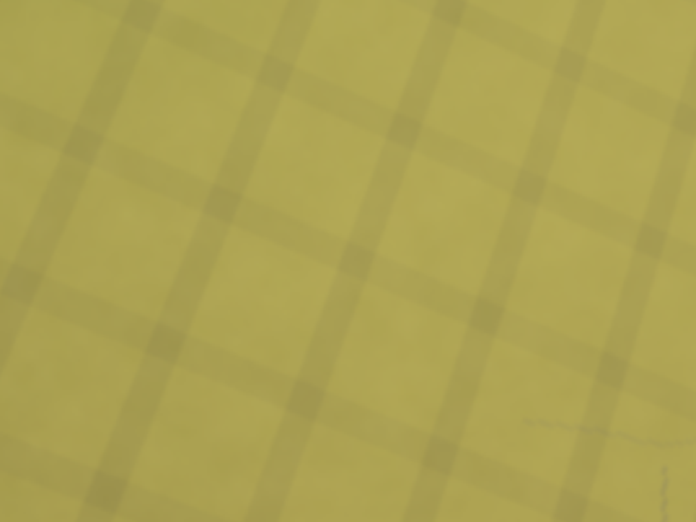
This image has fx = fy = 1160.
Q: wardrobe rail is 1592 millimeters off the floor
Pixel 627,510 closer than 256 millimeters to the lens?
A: yes
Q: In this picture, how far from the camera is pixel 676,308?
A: 195 millimeters
